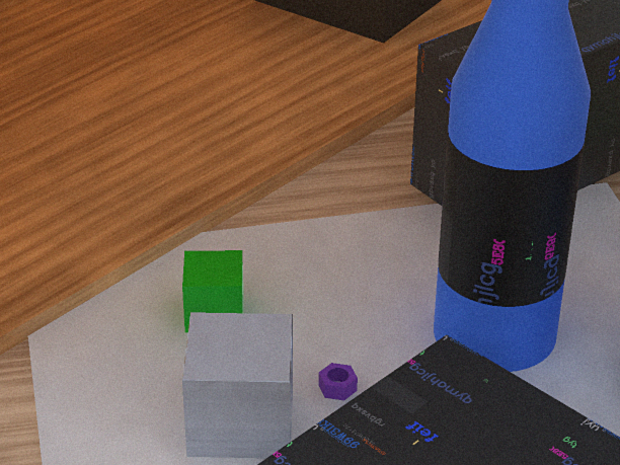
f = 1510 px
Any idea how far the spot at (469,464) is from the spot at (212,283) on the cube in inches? 6.4in
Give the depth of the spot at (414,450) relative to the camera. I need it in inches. 25.5in
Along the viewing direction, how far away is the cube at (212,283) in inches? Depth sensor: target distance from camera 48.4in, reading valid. 48.4in
